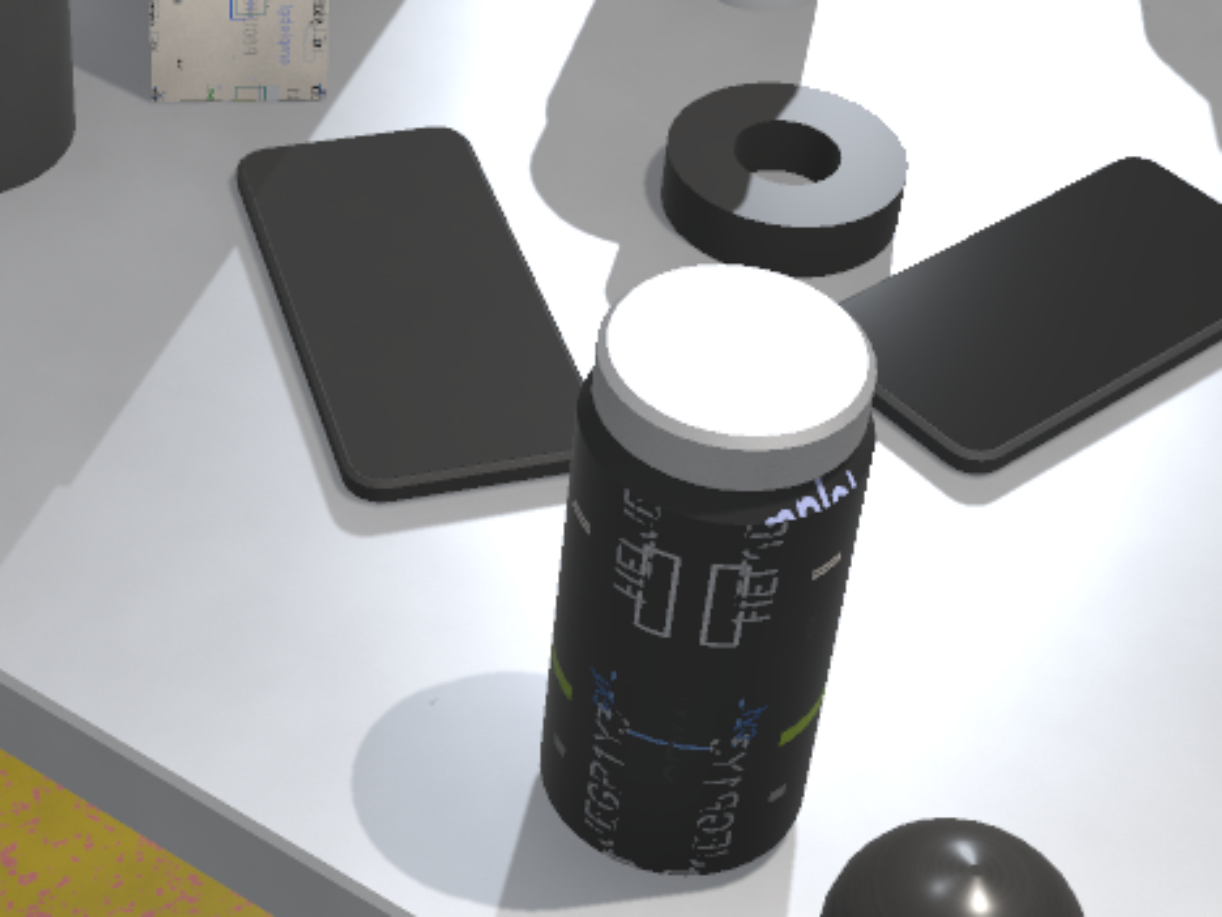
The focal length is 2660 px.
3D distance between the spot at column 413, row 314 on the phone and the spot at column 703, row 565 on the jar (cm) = 21.9
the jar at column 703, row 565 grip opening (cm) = 5.9
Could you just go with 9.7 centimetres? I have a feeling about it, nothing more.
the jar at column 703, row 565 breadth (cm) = 5.9
